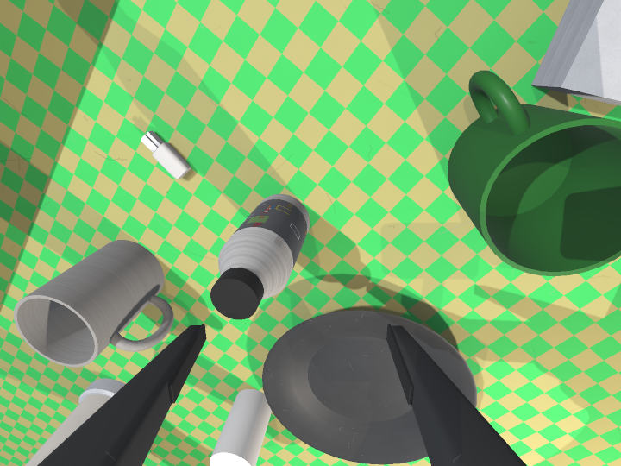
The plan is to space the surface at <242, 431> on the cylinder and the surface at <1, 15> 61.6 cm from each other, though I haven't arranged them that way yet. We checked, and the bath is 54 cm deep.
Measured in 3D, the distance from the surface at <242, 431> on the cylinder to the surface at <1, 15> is 44.4 cm.
